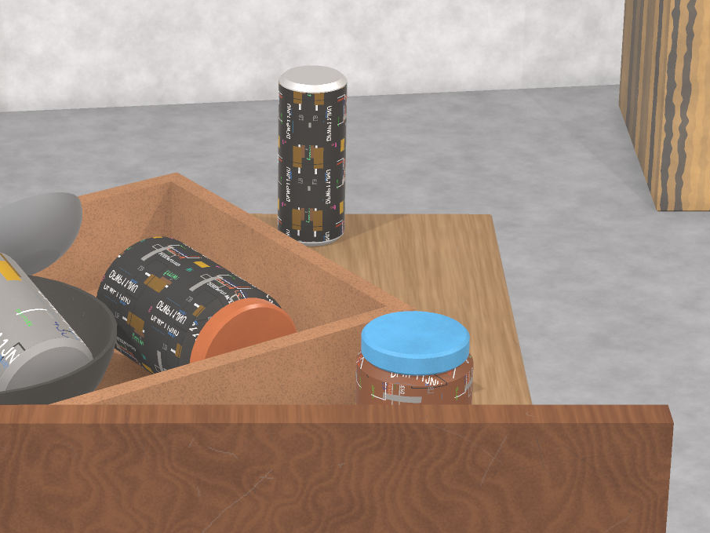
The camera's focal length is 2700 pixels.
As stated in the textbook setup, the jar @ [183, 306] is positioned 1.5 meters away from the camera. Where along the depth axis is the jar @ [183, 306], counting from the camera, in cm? The depth is 150 cm.
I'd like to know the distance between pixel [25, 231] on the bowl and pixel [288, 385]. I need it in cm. Straight line: 19 cm.
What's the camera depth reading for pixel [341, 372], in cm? 150 cm from the camera.
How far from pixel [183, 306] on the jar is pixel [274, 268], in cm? I get 12 cm.
